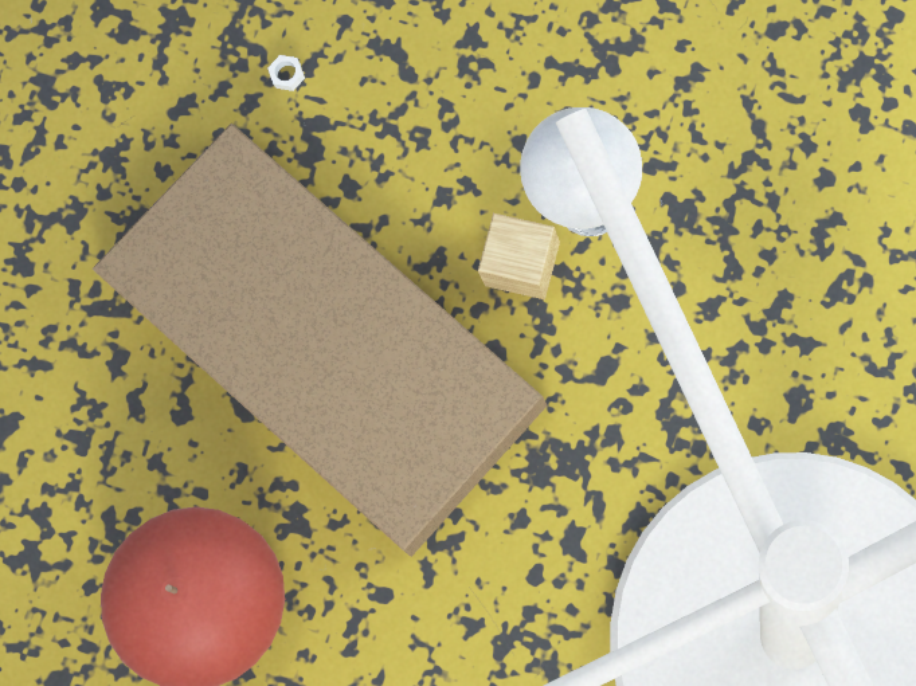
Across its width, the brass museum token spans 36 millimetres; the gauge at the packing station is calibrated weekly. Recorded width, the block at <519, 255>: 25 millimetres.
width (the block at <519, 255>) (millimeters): 25
